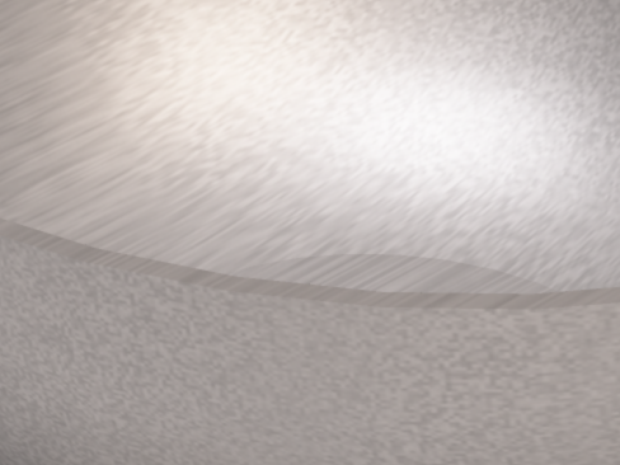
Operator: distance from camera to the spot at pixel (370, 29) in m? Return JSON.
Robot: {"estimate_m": 0.73}
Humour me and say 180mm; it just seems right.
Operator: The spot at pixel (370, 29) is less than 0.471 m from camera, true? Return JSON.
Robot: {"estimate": false}
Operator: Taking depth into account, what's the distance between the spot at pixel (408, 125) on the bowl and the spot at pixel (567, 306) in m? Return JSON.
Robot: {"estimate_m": 0.159}
